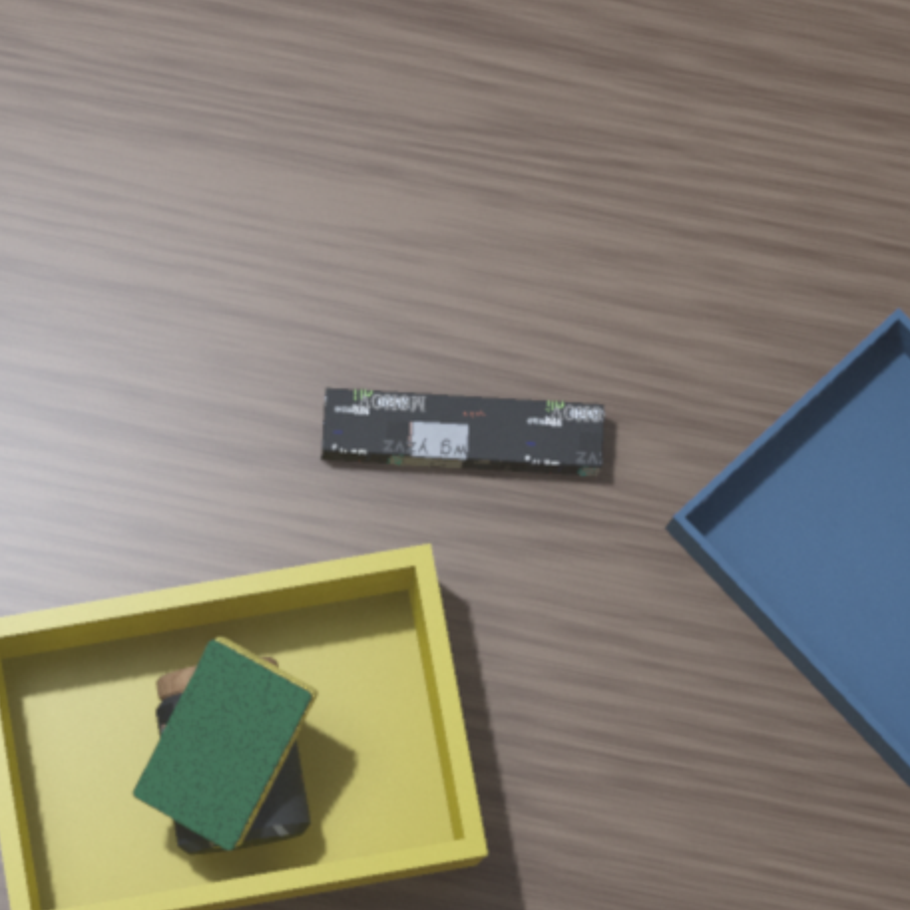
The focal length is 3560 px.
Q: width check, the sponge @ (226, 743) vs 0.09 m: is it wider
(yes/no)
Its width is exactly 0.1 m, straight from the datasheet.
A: yes
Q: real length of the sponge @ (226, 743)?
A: 0.16 m
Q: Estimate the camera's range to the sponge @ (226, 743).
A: 3 m
